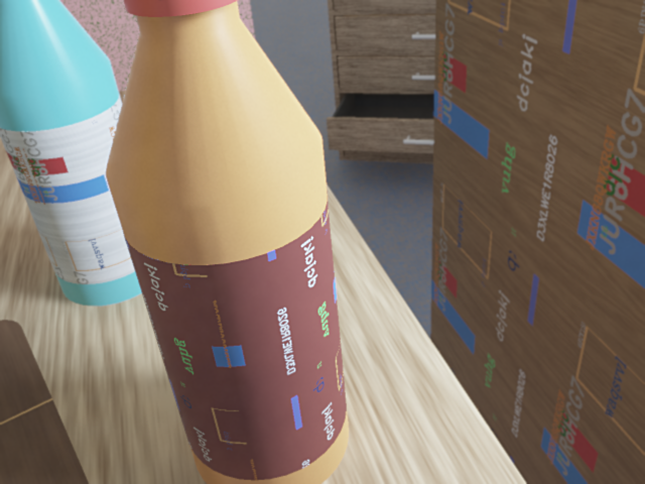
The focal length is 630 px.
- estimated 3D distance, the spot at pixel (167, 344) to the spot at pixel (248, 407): 0.033 m
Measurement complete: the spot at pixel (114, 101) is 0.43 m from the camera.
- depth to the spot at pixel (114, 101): 0.43 m
